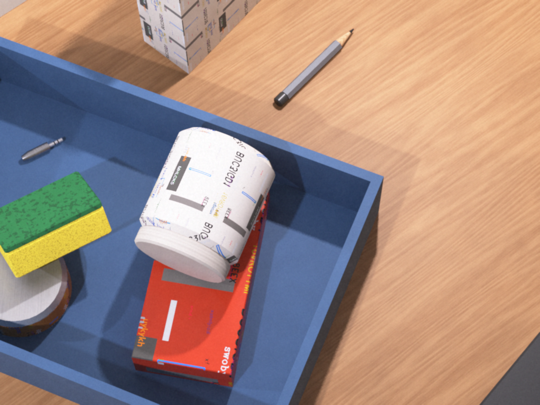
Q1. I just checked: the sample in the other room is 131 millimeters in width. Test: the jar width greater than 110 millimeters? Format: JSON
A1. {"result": false}

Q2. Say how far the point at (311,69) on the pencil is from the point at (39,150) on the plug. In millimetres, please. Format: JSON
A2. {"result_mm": 259}

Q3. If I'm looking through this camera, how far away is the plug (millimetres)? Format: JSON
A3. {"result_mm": 1278}

